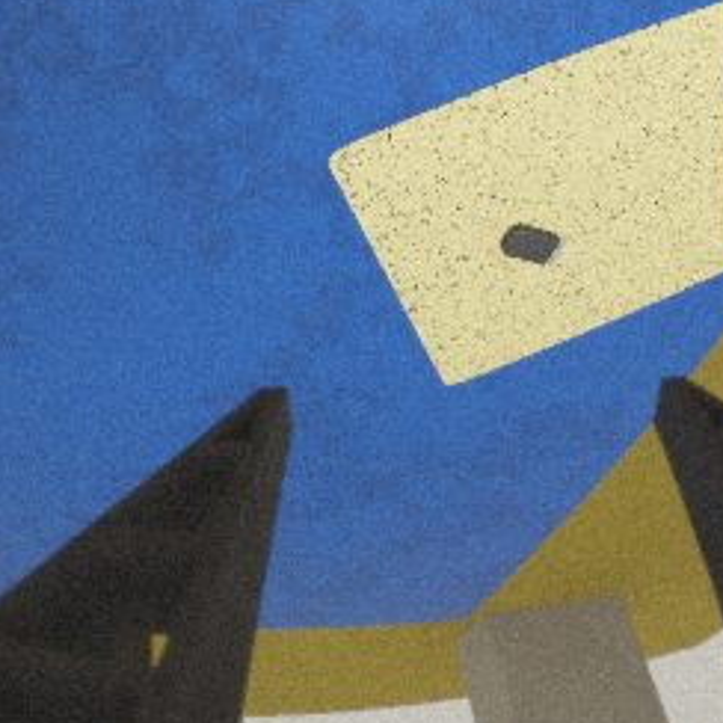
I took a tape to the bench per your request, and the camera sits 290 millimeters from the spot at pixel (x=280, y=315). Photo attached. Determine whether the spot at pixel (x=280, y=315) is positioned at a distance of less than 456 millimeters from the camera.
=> Yes.
